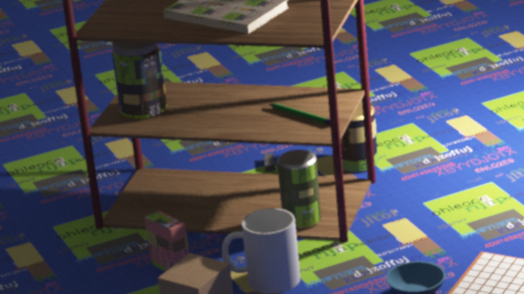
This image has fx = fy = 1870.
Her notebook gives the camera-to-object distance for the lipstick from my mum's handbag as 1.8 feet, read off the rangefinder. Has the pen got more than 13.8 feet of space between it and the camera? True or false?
False.

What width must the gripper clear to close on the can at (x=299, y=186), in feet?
0.2 feet.

